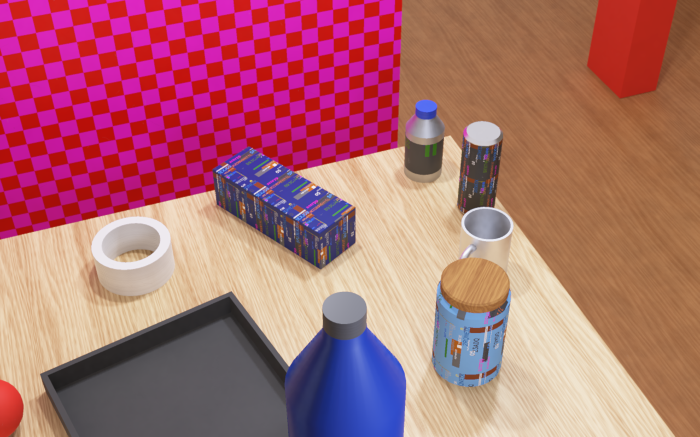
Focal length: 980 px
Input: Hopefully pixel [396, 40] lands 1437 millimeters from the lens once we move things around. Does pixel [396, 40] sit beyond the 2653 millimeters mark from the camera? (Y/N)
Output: N.
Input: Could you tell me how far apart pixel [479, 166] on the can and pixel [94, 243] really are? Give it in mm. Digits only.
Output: 517
